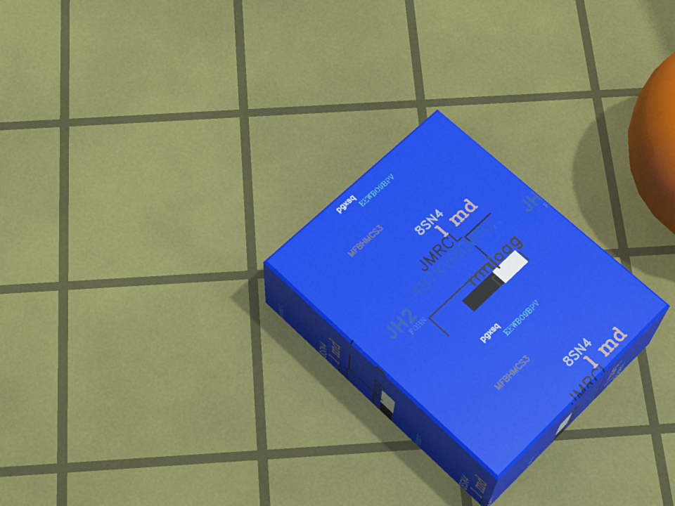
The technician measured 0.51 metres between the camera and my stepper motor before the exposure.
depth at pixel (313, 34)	0.46 metres
